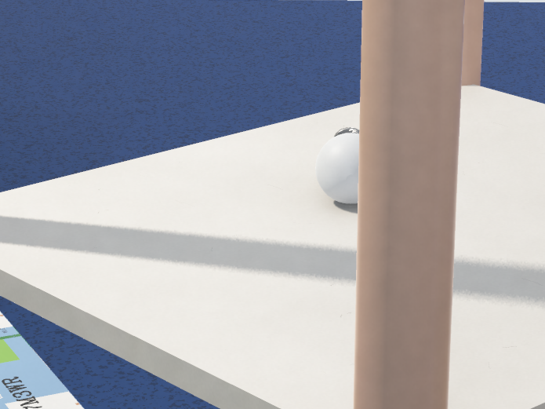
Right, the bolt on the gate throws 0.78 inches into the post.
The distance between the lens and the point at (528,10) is 196 inches.
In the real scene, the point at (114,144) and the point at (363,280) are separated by 134.8 inches, point to point.
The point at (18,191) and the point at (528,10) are 177.6 inches apart.
